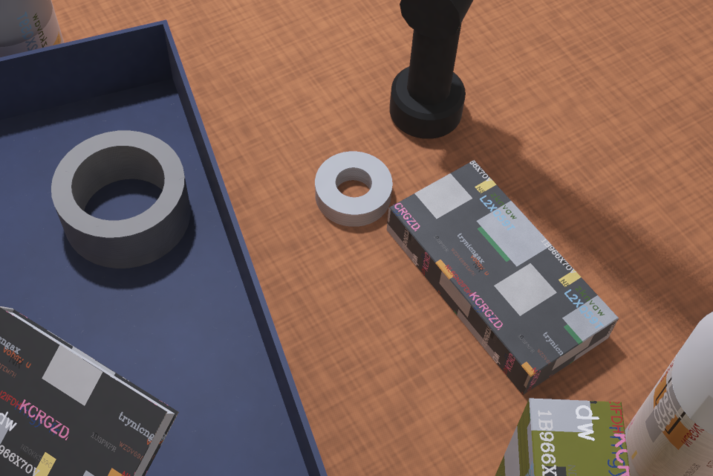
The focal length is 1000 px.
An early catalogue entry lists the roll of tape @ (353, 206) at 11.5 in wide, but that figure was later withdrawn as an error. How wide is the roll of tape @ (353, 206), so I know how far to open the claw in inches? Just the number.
2.6

